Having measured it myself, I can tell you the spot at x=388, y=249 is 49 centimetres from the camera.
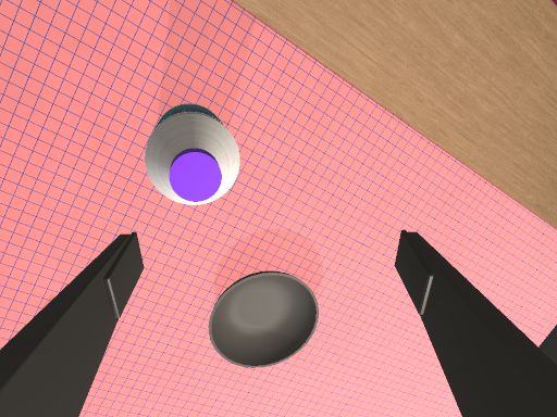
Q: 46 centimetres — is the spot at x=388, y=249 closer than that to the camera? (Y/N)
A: N
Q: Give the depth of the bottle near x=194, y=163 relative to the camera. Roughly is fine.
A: 23 centimetres
